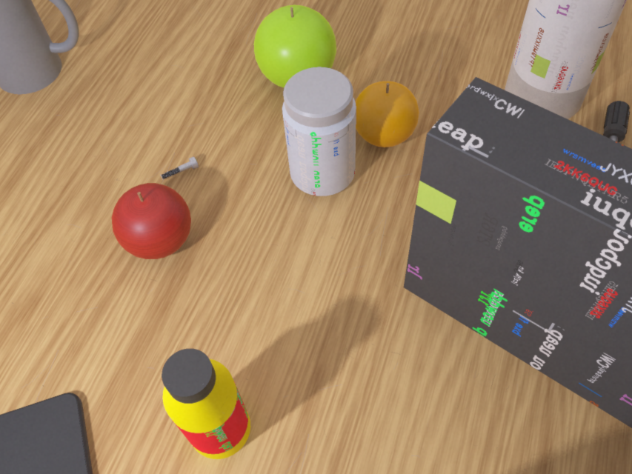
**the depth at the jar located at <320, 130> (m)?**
~0.513 m.

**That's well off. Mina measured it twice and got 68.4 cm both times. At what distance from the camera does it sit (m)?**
0.684 m.

